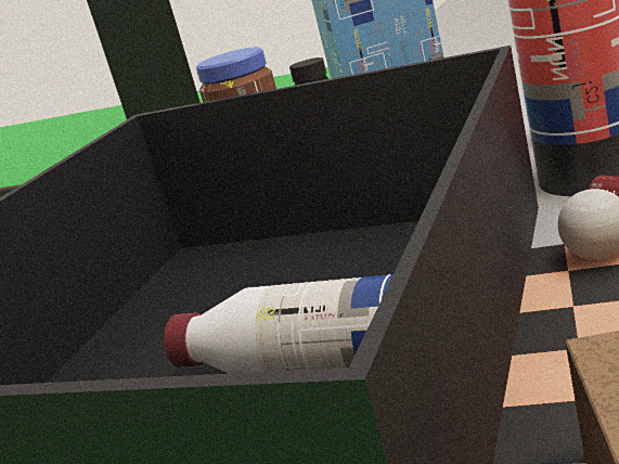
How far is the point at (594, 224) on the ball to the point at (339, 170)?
210 mm

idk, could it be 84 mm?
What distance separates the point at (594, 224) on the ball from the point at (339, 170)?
210 mm

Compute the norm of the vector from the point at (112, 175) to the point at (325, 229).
168 mm

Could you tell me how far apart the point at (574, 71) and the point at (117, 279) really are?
356 mm

